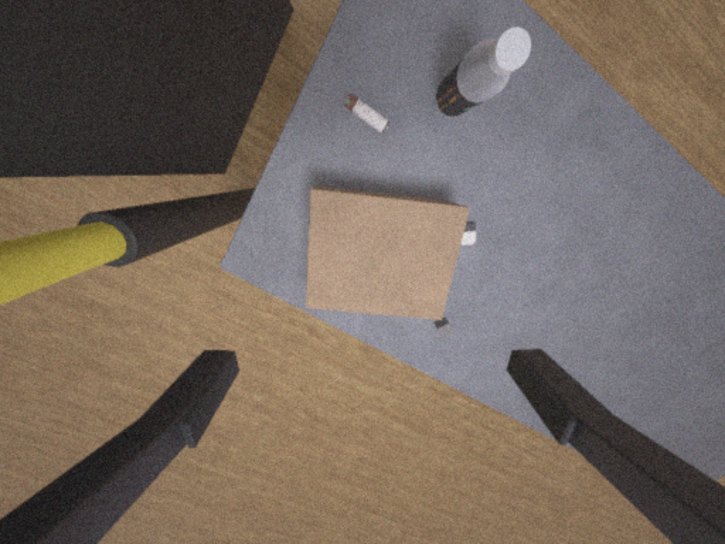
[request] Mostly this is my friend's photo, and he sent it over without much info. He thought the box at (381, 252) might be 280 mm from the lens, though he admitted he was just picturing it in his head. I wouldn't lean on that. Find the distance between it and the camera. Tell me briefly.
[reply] Somewhere near 367 mm.
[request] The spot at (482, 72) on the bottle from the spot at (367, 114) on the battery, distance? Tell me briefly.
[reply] Estimated: 156 mm.
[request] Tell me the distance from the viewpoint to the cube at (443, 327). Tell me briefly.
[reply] Roughly 478 mm.
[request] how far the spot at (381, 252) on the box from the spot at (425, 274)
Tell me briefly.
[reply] Around 73 mm, point to point.
